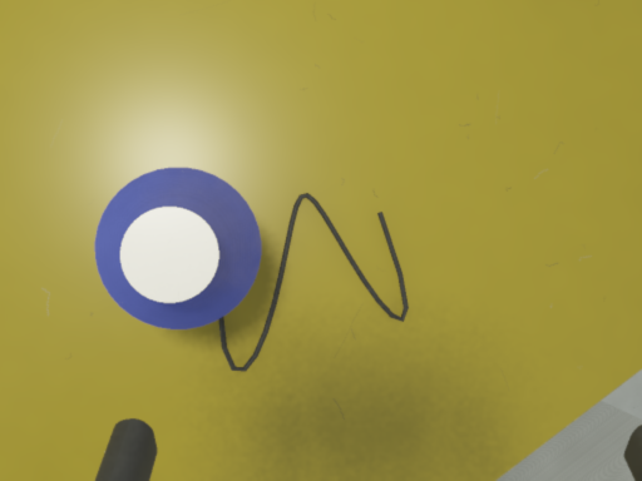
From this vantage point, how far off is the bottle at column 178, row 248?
0.201 metres

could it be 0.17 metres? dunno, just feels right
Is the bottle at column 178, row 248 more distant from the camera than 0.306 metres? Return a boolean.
False

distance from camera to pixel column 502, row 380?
0.401 metres

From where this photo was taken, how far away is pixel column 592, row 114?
0.406 metres

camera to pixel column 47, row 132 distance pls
0.355 metres

